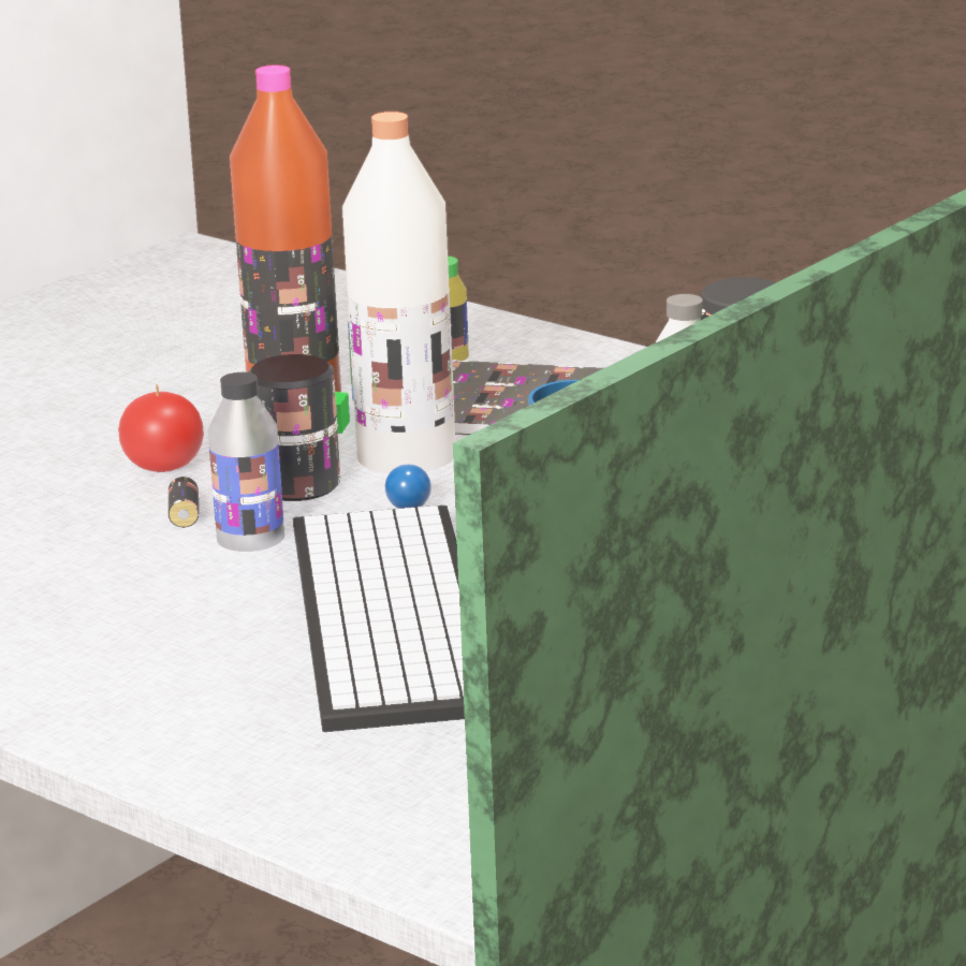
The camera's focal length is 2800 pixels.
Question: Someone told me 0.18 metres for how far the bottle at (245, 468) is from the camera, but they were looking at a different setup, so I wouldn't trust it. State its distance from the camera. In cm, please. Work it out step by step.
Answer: Real size ~ 5.6 cm
Opposite edges: (210, 464), (278, 459)
Apparent size = sqrt((278 - 210)**2 + (464 - 459)**2) = 68 px
Distance = focal length * real size / apparent size = 2800 * 5.6 / 68 = 230.6 cm
